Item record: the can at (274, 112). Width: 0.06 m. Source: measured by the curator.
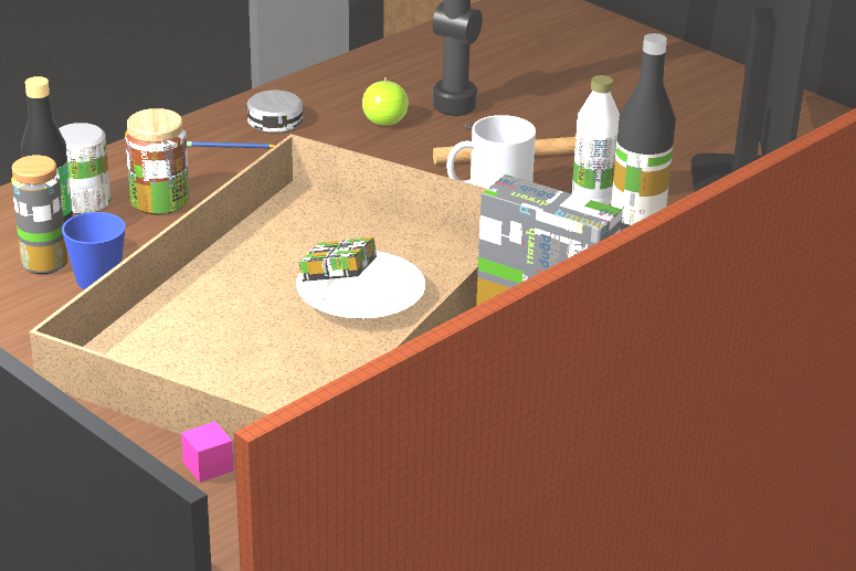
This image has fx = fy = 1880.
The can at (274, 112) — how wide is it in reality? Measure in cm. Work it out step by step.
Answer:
Real span = 6.0 cm (your figure)
No estimate is needed, so the answer is 6.0 cm.
